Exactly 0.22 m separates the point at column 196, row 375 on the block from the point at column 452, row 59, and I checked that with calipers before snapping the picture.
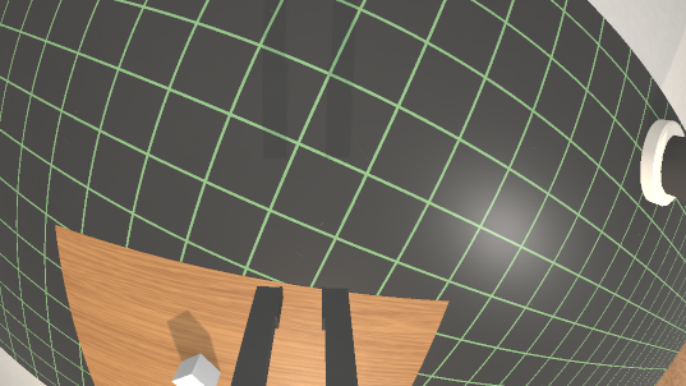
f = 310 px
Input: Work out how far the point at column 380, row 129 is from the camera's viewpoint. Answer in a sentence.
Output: Along the camera's viewing axis, the point at column 380, row 129 is 0.141 m out.
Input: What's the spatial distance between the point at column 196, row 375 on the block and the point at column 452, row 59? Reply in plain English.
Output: Straight-line distance, the point at column 196, row 375 on the block to the point at column 452, row 59: 0.22 m.
